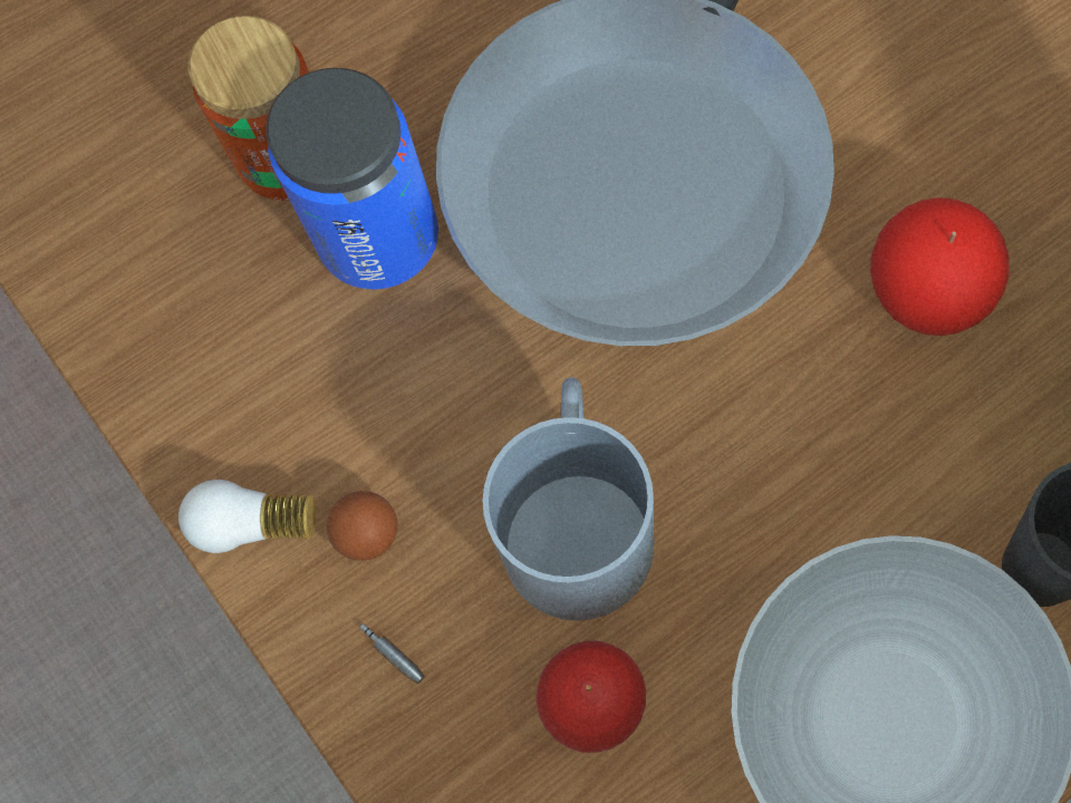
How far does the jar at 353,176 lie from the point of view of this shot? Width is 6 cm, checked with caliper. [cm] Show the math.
Actual span = 6.0 cm (as stated)
Opposite edges: (293, 208), (413, 148)
Apparent span = √((413 - 293)² + (208 - 148)²) = 134 px
Focal length ≈ 1540 px
Depth = focal length · actual span / apparent span = 1540 · 6.0 / 134 = 69.0 cm
